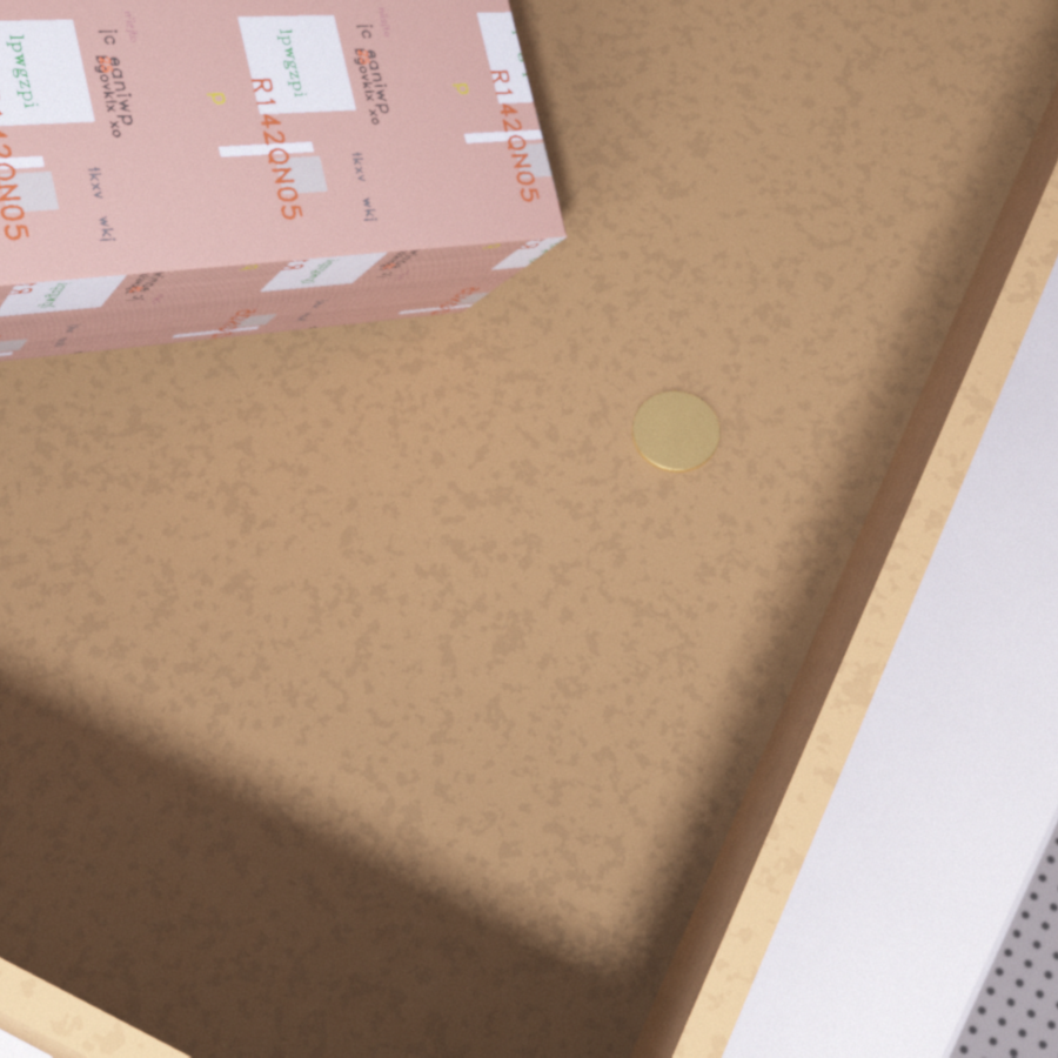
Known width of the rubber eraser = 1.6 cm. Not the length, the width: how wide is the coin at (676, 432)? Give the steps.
Distance from the camera ≈ 50.8 cm
Edges: (631, 432), (720, 432)
Size in pixels = 720 − 631 = 89 px
Focal length ≈ 1820 px
Actual size = distance from the camera × size in pixels / focal length = 50.8 × 89 / 1820 = 2.5 cm
